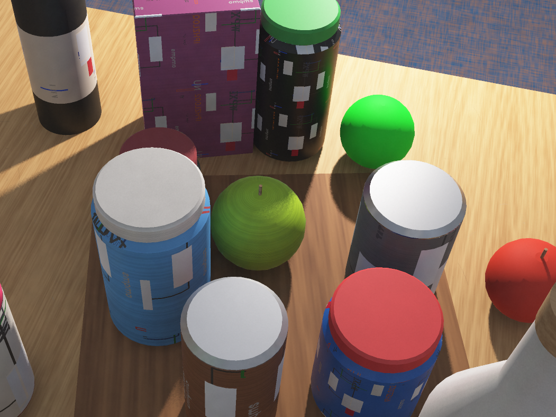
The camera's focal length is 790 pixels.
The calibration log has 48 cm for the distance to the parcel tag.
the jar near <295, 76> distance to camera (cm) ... 64.5
